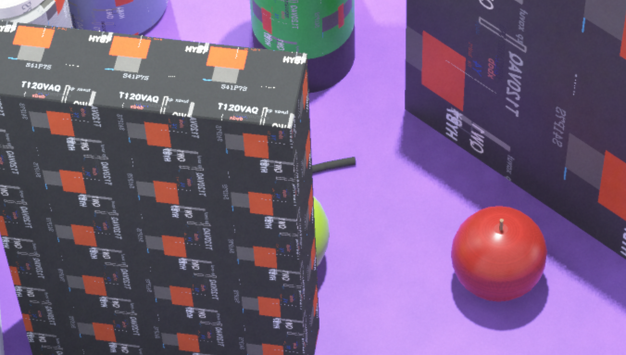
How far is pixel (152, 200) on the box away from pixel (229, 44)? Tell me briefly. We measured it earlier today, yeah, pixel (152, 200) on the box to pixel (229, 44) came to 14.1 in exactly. The 3D distance between pixel (152, 200) on the box and pixel (229, 44) comes to 14.1 in.
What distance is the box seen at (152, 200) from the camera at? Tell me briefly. The distance between the lens and the box seen at (152, 200) is 47.3 in.
